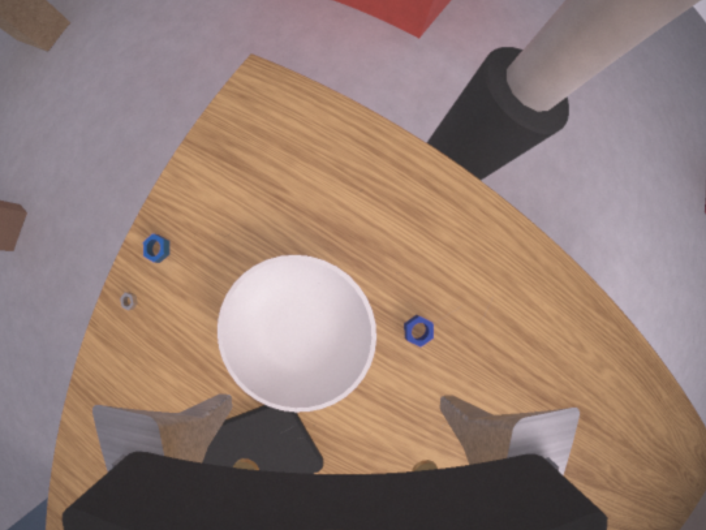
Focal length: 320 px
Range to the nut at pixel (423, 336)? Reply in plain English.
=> The camera is 22.3 cm from the nut at pixel (423, 336).
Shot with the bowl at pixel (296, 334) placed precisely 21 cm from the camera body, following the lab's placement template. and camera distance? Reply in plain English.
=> The camera is 21 cm from the bowl at pixel (296, 334).
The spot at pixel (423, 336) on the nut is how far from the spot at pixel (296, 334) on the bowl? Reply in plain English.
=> I get 8.7 cm.
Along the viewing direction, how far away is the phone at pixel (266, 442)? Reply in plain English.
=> The camera is 20.2 cm from the phone at pixel (266, 442).
